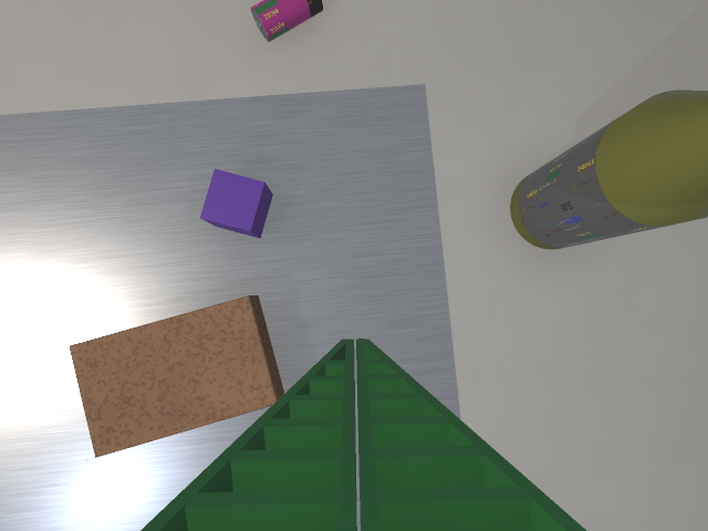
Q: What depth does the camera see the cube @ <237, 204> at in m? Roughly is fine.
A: 0.29
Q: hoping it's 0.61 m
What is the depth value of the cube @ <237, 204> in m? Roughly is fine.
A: 0.29
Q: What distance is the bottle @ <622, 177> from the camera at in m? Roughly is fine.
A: 0.2
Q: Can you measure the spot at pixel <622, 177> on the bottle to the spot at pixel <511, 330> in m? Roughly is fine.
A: 0.15
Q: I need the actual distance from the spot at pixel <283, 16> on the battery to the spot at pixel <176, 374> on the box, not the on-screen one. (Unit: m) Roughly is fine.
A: 0.27
